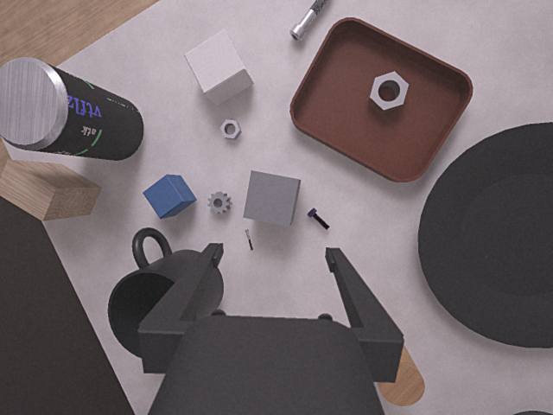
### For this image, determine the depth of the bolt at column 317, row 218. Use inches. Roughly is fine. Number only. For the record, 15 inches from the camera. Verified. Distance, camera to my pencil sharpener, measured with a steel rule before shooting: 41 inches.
15

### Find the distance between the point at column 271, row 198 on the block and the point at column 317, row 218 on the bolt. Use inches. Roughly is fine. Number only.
3

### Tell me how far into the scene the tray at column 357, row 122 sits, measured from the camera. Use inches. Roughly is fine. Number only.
14

